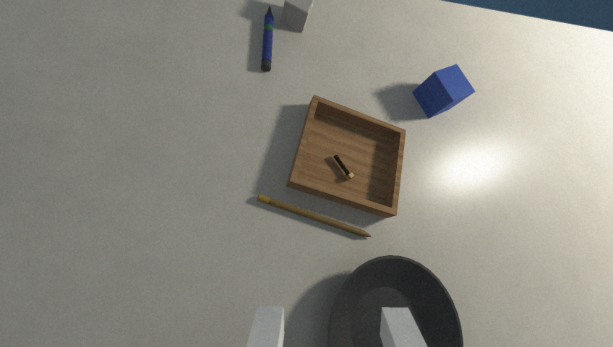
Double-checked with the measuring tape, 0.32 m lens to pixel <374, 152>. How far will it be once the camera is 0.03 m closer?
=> It works out to 0.29 m.
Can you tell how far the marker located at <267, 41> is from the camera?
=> The camera is 0.317 m from the marker located at <267, 41>.
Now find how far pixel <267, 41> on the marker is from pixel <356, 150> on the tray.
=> 0.173 m
